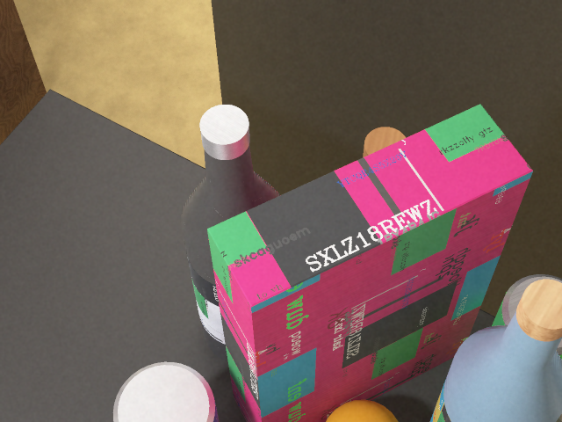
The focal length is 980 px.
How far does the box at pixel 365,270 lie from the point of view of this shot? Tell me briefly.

Close to 58.7 cm.

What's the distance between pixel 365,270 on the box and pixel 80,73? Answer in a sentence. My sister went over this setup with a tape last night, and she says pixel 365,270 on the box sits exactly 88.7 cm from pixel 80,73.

It comes to 88.7 cm.

